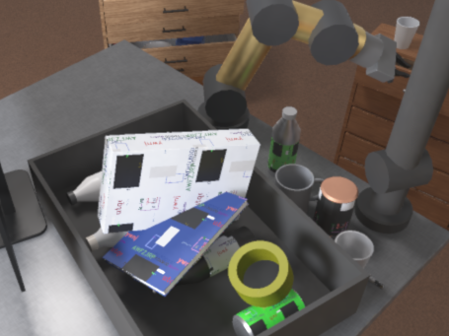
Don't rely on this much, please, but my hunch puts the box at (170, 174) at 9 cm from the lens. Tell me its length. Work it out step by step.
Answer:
Distance ~ 105.9 cm
Opposite edges: (101, 184), (250, 177)
Apparent size = sqrt((250 - 101)**2 + (184 - 177)**2) = 149 px
Focal length ~ 560 px
Physical size = distance * apparent size / focal length = 105.9 * 149 / 560 = 28.2 cm
